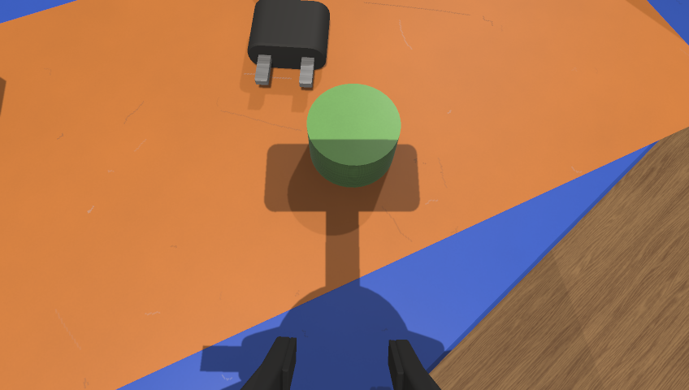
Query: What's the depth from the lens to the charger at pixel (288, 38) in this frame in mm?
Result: 211 millimetres
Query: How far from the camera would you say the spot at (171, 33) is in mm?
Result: 234 millimetres
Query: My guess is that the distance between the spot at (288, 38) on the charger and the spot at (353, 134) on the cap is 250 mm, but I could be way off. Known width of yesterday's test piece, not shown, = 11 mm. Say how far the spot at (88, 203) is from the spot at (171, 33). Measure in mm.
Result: 102 millimetres
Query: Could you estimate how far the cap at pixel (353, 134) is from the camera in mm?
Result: 185 millimetres
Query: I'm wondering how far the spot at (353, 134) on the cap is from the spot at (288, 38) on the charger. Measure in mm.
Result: 65 millimetres
